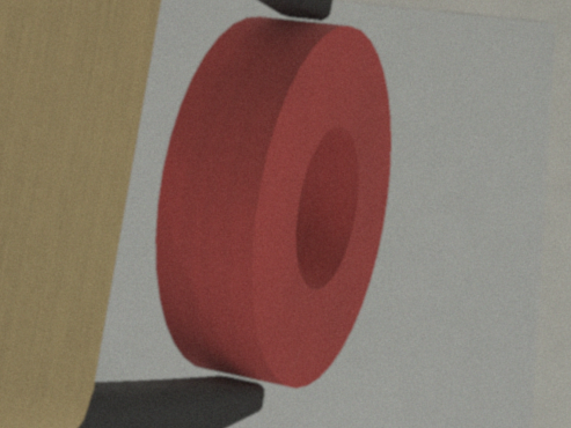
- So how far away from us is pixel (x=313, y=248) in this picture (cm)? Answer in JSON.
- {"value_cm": 30.5}
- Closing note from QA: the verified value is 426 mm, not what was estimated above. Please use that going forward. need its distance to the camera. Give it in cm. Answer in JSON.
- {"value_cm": 42.6}
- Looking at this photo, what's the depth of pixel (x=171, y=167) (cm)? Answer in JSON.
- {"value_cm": 36.8}
